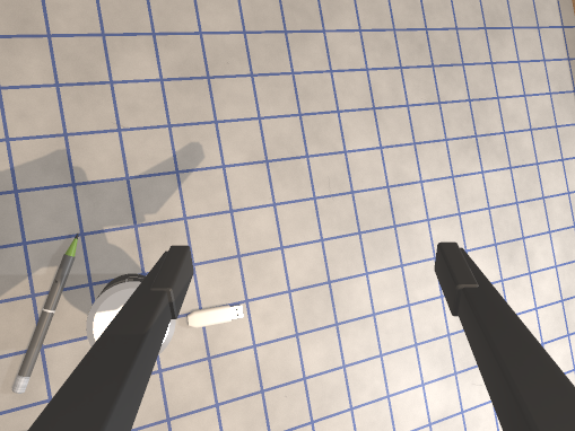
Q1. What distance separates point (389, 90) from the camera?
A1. 0.529 m.

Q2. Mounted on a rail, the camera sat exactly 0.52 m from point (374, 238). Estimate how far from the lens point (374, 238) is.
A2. 0.52 m.

